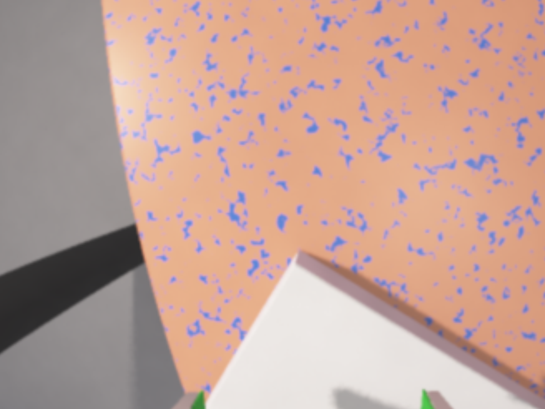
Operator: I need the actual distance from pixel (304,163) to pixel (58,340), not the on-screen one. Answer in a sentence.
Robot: My estimate is 118.2 centimetres.
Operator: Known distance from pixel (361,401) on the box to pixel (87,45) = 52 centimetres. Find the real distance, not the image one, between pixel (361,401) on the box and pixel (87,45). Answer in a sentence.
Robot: I get 52 centimetres.
